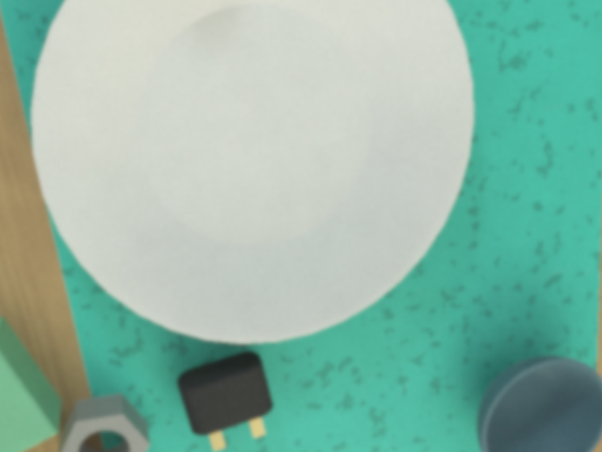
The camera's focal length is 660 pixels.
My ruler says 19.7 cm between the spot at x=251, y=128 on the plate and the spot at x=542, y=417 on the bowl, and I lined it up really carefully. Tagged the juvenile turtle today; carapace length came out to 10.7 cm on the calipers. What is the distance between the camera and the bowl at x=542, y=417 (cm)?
31.6
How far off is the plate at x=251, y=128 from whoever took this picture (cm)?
24
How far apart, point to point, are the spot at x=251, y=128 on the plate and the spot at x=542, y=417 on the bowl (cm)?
19.7
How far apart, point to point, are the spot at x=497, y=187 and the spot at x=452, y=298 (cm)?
5.1
